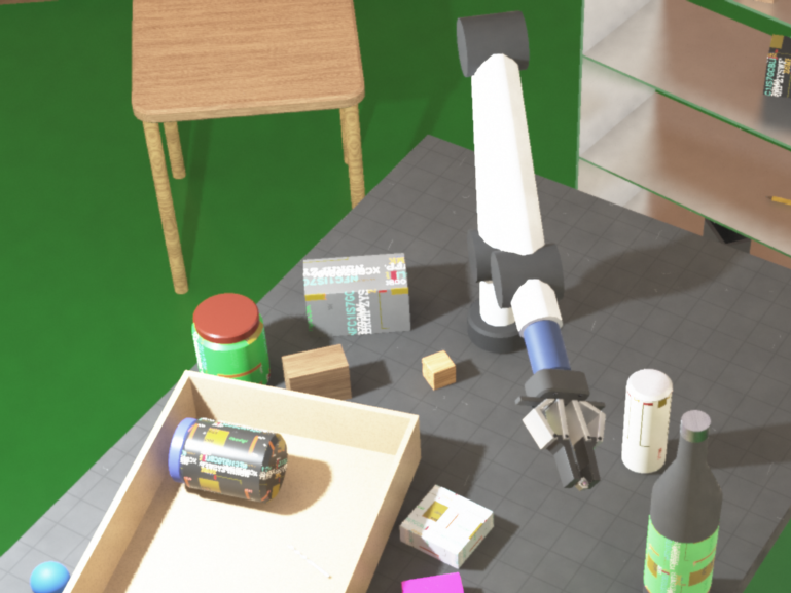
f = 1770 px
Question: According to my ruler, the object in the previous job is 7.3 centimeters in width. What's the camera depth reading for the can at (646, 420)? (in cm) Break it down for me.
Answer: Actual size ≈ 5.1 cm
Edge pixels: (625, 419), (668, 423)
Size in the image = √((668 − 625)² + (423 − 419)²) = 43 px
Depth = focal length × actual size ÷ size in the image = 1770 × 5.1 ÷ 43 = 209.9 cm
